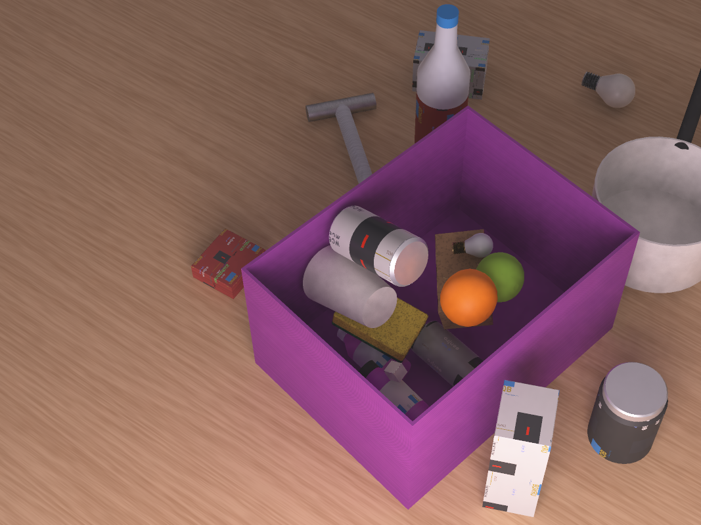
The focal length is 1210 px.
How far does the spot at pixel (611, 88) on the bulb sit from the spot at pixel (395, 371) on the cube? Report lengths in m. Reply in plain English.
Looks like 0.65 metres.
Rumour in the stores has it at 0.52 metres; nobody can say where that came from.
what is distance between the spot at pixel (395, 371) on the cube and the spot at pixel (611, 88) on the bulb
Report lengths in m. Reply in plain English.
Roughly 0.65 metres.
